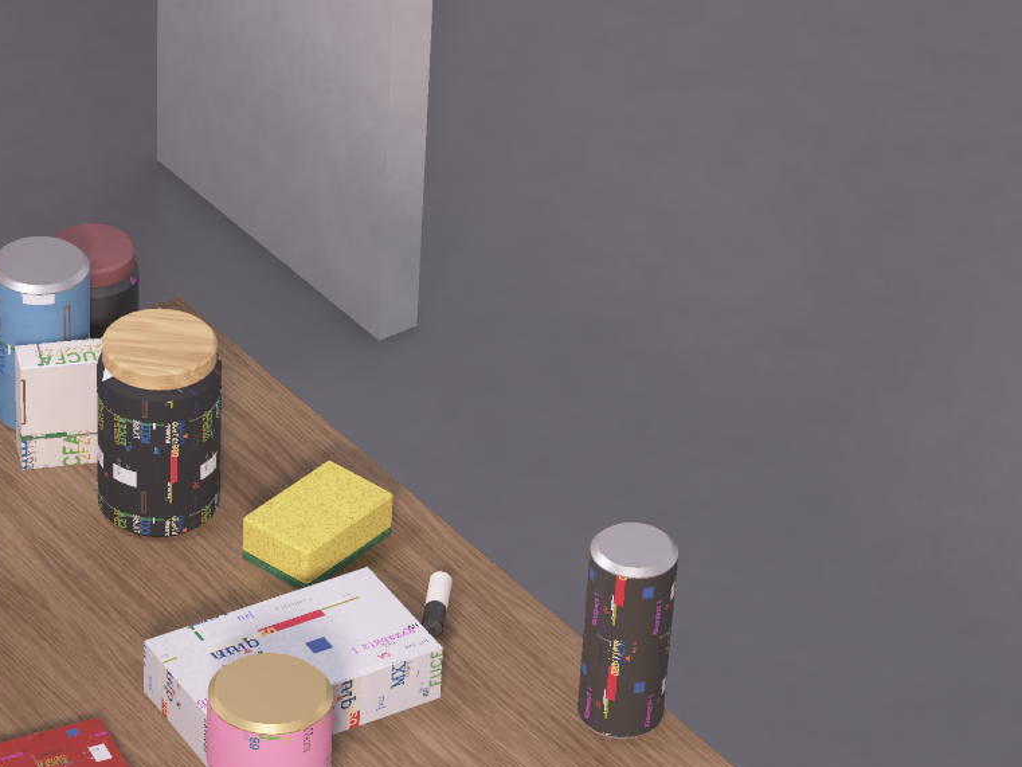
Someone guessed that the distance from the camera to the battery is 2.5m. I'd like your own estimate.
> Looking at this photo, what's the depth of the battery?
2.86m
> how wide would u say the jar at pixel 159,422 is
0.08m
